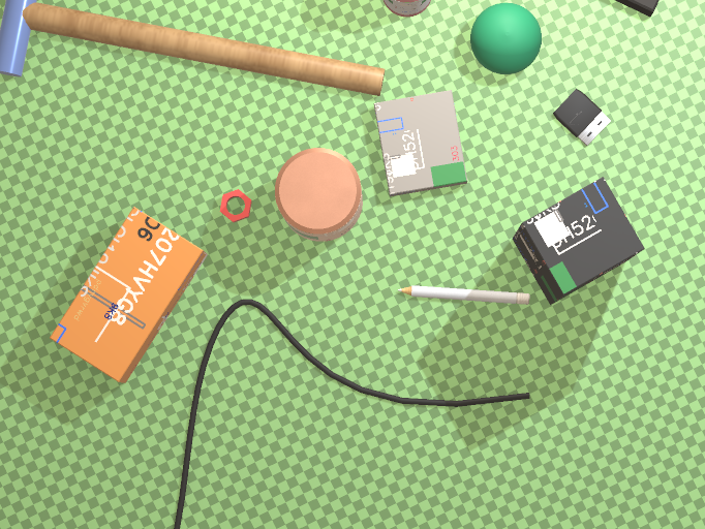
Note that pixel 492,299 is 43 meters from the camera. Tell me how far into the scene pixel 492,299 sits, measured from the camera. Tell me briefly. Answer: I think there's been a mix-up: it looks like 2.51 meters, not 43 meters.
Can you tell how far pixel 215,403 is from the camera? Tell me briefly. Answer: It's about 2.52 meters away.
